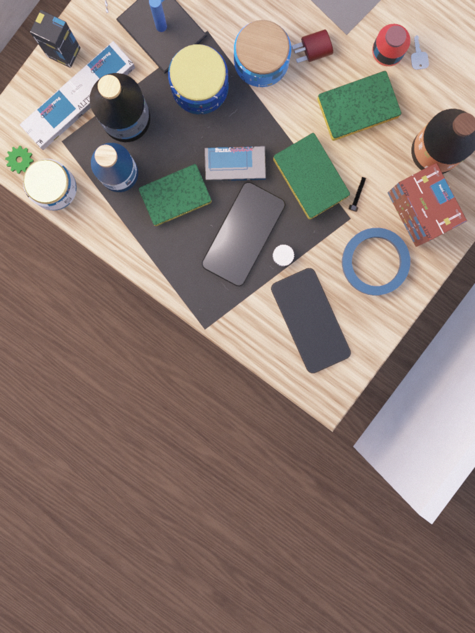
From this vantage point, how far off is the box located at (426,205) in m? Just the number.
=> 2.12
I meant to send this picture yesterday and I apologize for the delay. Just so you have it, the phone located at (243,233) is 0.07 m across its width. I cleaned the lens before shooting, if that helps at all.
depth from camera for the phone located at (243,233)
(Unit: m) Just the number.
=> 2.19
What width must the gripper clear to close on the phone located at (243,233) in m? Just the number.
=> 0.07
